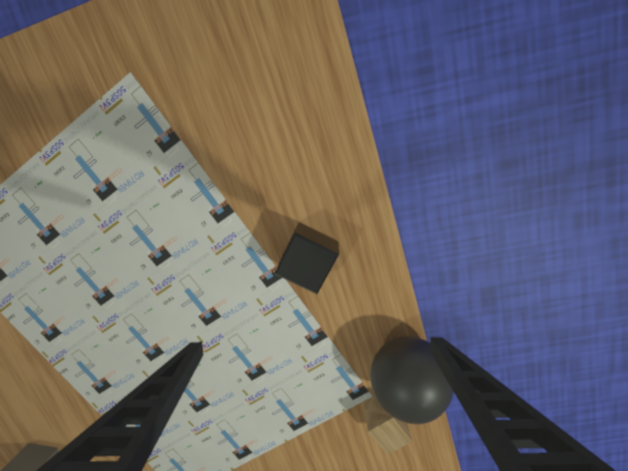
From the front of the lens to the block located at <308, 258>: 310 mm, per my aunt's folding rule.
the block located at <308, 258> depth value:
310 mm
